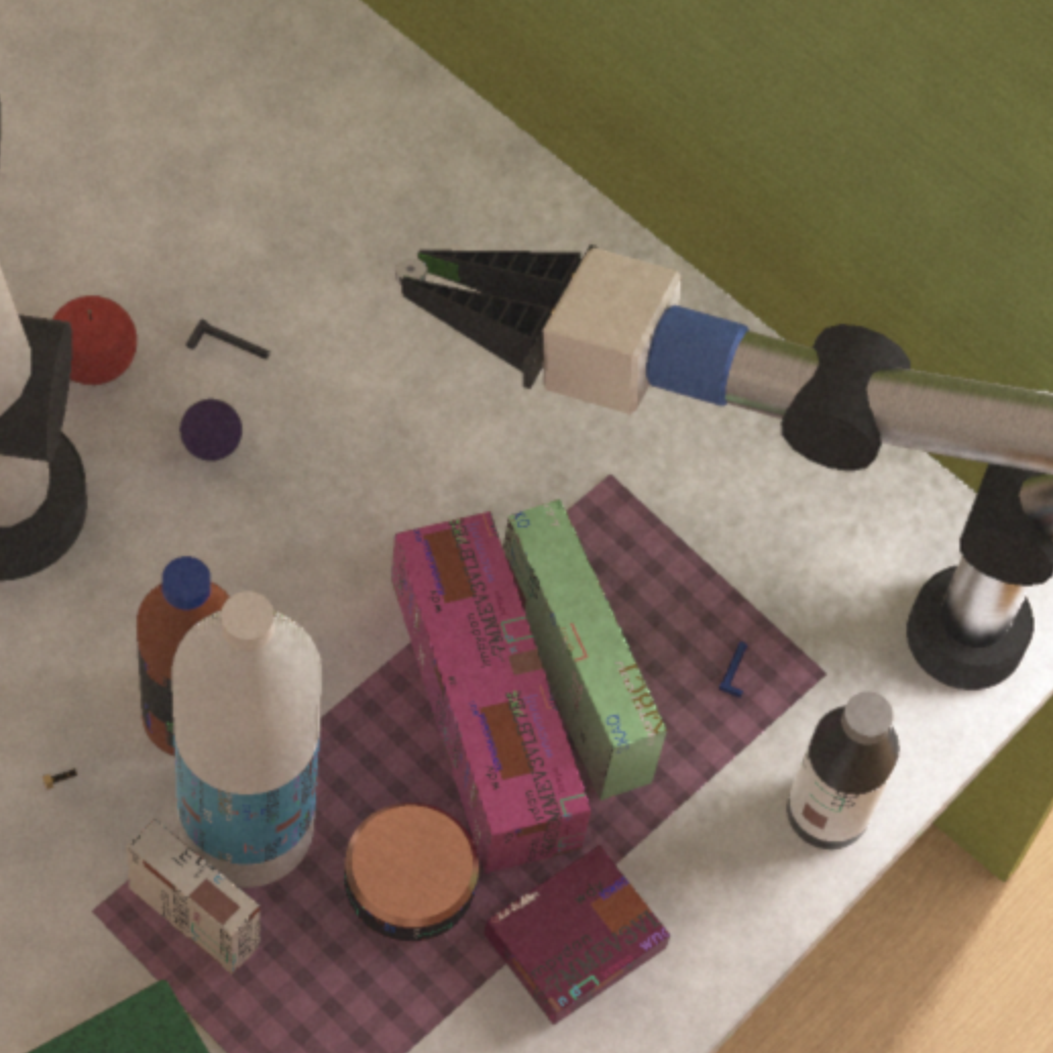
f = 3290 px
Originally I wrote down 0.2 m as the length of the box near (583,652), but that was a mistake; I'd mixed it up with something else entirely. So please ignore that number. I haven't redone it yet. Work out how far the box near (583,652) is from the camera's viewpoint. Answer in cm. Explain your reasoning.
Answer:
Actual size ≈ 19.3 cm
Edge pixels: (520, 512), (641, 784)
Size in pixels = sqrt((641 - 520)^2 + (784 - 512)^2) = 298 px
Distance = focal length * actual size / size in pixels = 3290 * 19.3 / 298 = 213.1 cm
